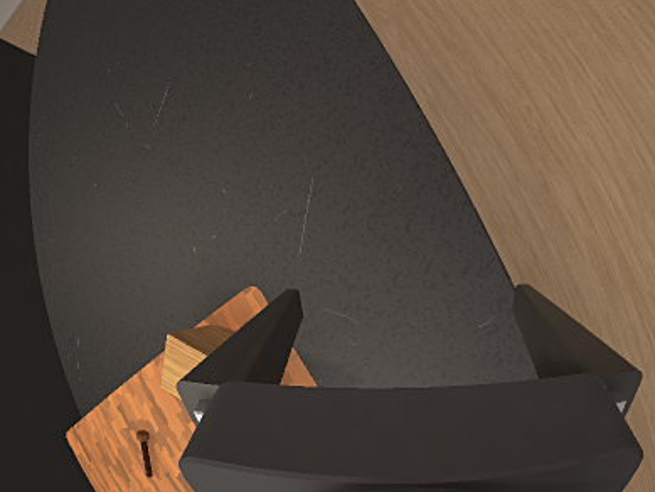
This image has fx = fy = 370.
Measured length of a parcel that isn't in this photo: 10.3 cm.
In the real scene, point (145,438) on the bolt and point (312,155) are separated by 32.4 cm, point to point.
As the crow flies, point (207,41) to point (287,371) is 32 cm.
